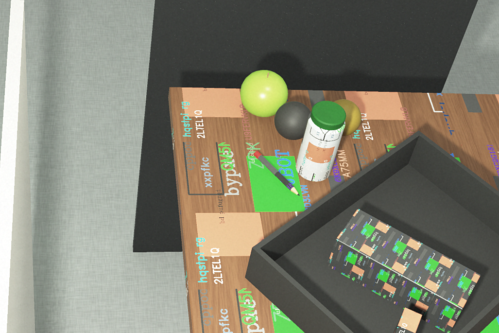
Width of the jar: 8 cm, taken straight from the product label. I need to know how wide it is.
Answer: 8 cm
